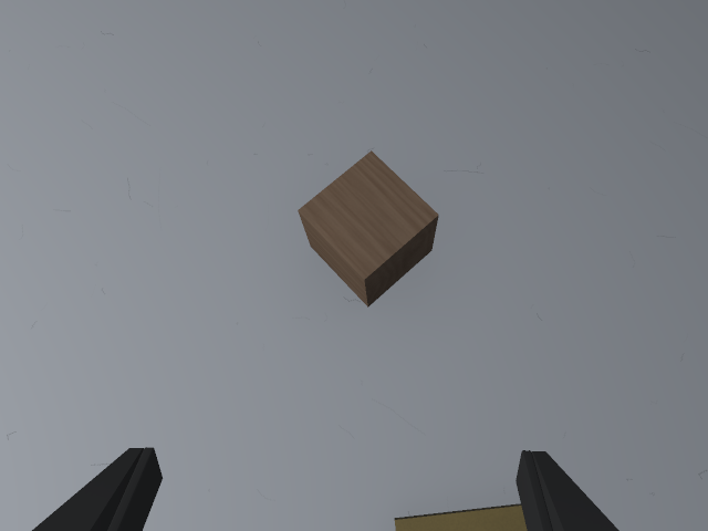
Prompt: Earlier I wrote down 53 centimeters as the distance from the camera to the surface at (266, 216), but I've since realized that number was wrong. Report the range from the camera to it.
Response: 27.4 centimeters.

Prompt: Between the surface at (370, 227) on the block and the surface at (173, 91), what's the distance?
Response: 14.5 centimeters.

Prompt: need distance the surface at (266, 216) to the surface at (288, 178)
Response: 2.2 centimeters.

